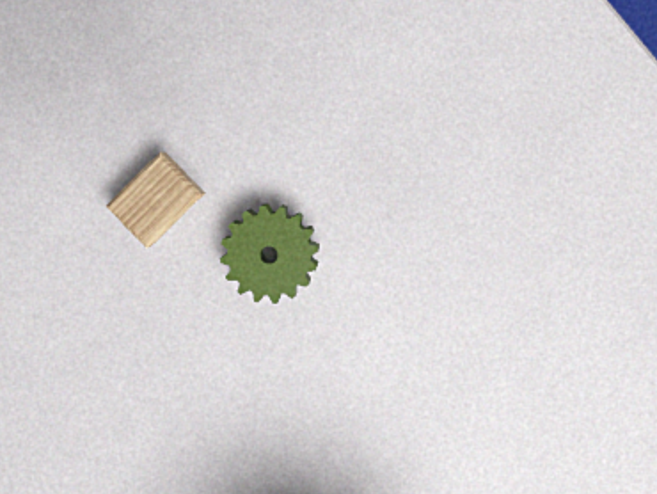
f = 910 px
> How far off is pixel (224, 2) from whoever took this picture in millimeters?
About 345mm
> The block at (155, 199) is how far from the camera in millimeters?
About 342mm
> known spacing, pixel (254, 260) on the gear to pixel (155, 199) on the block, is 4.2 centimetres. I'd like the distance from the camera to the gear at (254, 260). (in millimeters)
About 329mm
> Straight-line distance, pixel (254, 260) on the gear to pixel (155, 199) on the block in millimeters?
42mm
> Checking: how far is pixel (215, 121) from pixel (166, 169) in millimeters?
About 27mm
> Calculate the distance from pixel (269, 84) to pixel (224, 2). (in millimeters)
About 33mm
